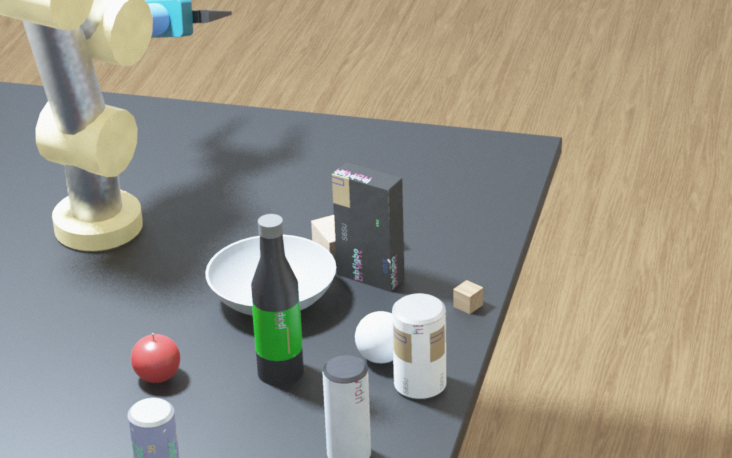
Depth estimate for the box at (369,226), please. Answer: It's 244 centimeters away.
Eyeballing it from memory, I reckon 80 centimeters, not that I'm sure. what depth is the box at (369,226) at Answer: 244 centimeters from the camera.
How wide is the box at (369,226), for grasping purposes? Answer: Maybe 10 centimeters.
